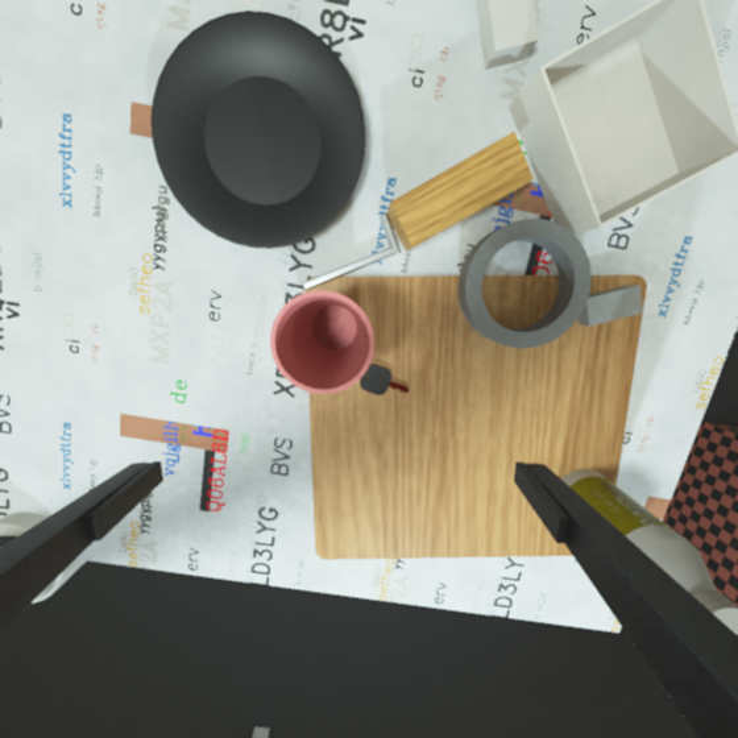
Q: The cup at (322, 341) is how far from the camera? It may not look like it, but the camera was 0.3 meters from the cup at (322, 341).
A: It's 0.3 meters away.
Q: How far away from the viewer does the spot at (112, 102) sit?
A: Depth: 0.265 meters.
